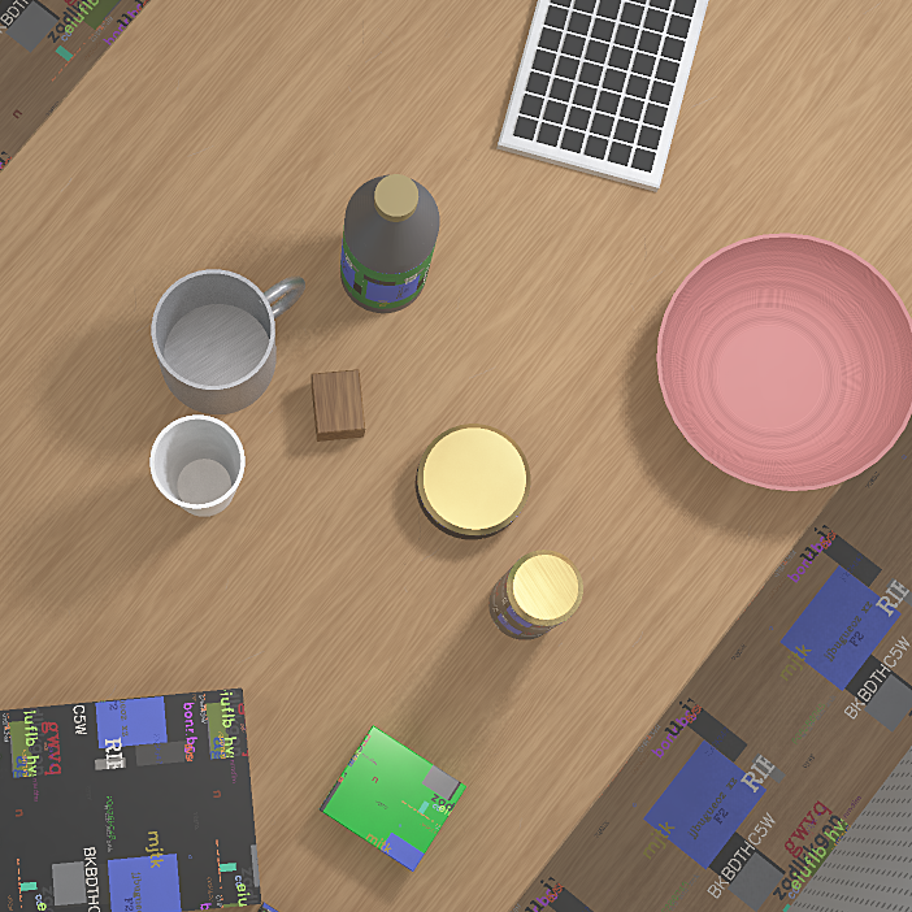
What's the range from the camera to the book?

Approximately 4.7 ft

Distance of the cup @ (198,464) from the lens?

Approximately 4.9 ft

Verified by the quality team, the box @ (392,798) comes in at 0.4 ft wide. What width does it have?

0.4 ft

